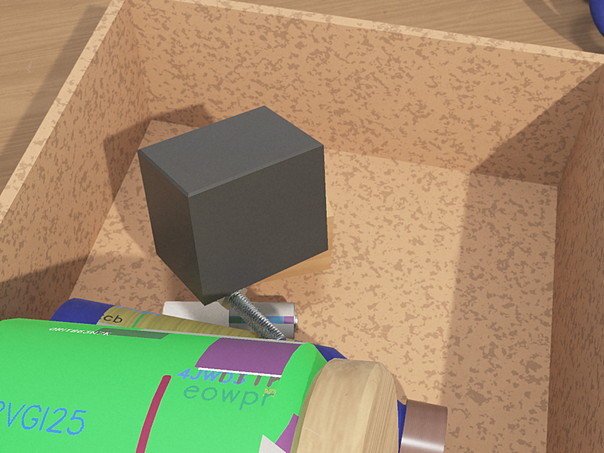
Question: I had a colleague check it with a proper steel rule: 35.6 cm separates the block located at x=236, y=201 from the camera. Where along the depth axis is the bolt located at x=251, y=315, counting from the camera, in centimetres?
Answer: 38.1 cm

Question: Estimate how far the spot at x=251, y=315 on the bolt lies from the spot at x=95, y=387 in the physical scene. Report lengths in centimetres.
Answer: 12.5 cm

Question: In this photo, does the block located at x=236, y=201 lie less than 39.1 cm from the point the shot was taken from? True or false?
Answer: true

